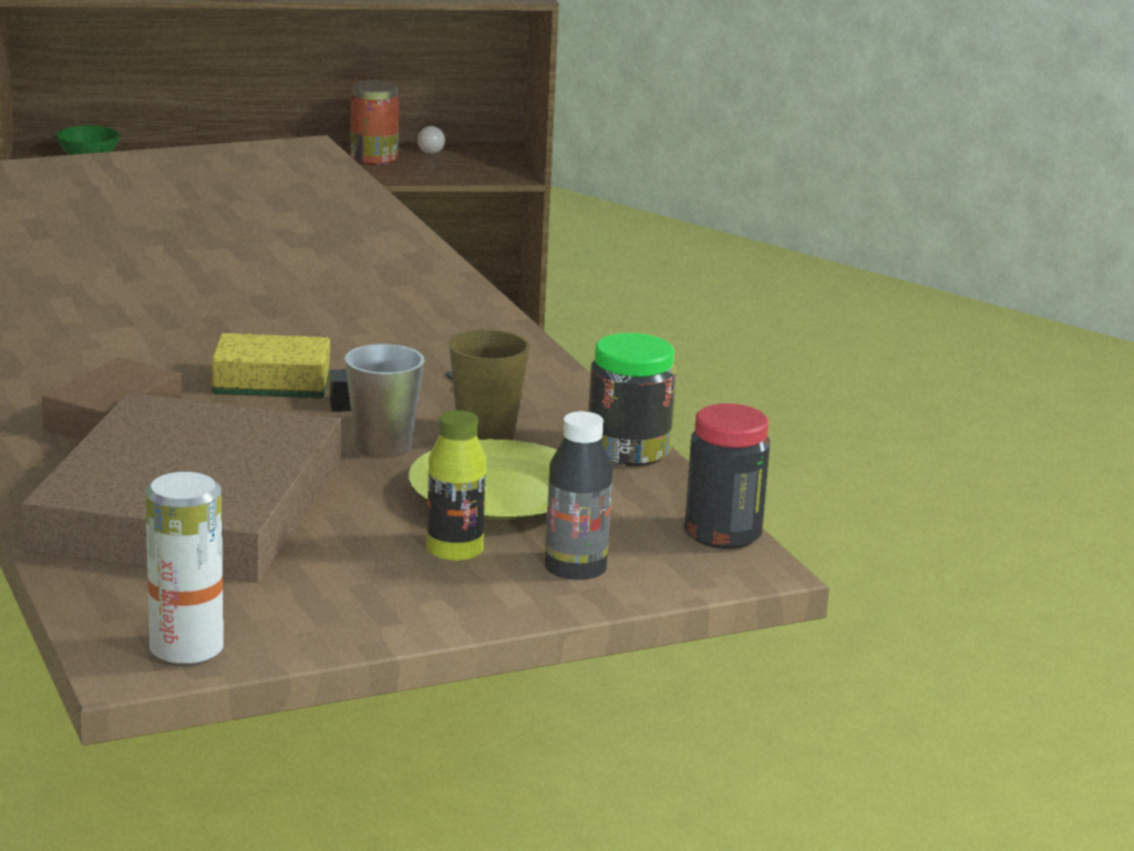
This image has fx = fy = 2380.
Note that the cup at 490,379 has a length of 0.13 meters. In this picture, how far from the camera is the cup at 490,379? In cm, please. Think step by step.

True size = 13.0 cm (as stated)
Opposite edges: (486, 439), (489, 331)
Size in pixels = √((489 - 486)² + (439 - 331)²) = 108 px
Depth = focal length × true size / size in pixels = 2380 × 13.0 / 108 = 286.5 cm
